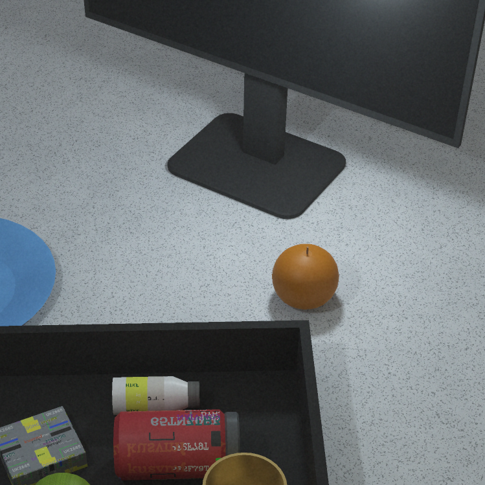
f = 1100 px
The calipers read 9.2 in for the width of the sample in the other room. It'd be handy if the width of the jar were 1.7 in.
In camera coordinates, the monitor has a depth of 55.1 in.
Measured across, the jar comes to 2.8 in.
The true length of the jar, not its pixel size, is 5.1 in.
